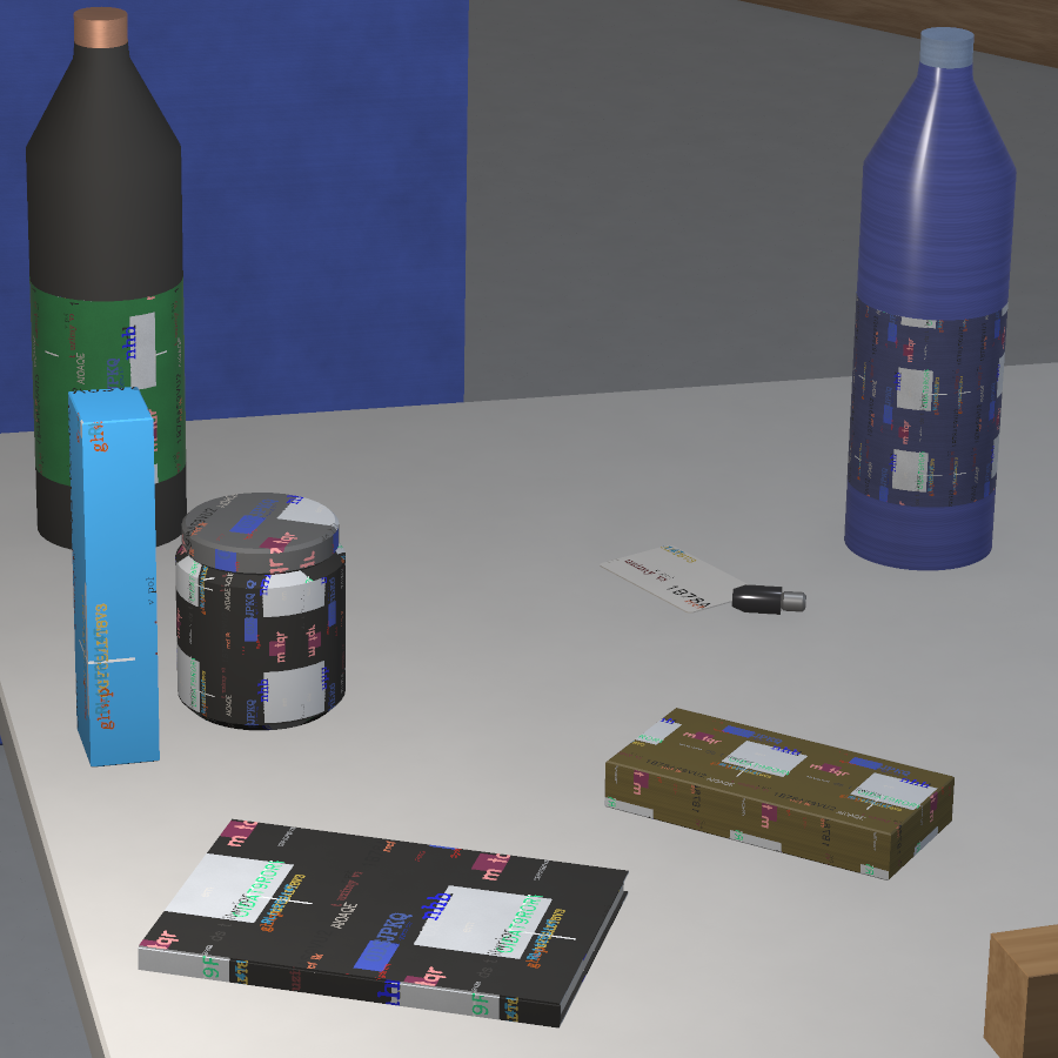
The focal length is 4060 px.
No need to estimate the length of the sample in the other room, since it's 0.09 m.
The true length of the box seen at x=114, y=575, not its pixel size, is 0.2 m.
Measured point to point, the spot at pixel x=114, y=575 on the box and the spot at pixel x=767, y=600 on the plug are 0.41 m apart.
